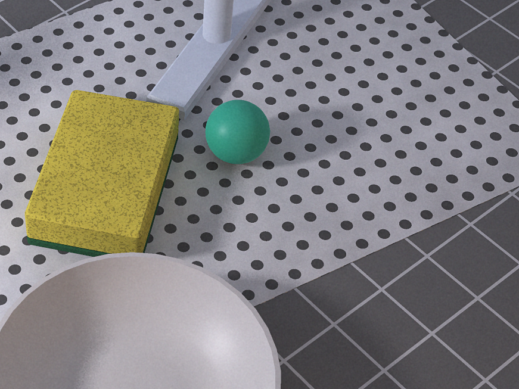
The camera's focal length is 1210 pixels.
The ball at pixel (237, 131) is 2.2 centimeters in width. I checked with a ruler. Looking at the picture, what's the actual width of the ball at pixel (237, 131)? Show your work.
Real size ≈ 2.2 cm (your figure)
No estimate is needed, so the answer is 2.2 cm.
